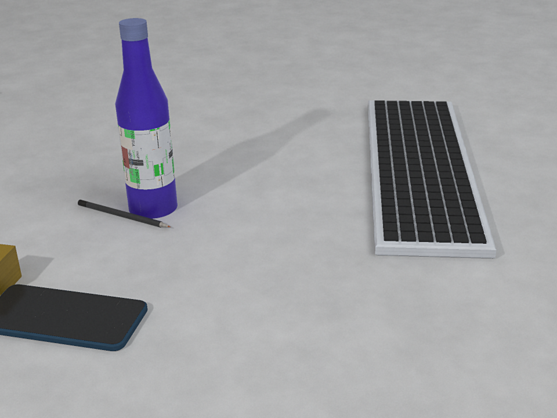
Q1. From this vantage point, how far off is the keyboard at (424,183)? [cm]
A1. About 97.7 centimeters from the camera.

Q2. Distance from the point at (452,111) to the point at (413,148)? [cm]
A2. Looks like 15.7 centimeters.

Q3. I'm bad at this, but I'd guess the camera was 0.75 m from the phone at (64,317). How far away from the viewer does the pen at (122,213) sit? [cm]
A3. About 93.9 centimeters from the camera.

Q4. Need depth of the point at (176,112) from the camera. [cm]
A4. It's roughly 123.5 centimeters from the lens.

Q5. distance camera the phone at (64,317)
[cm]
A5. Its depth is about 75.8 centimeters.

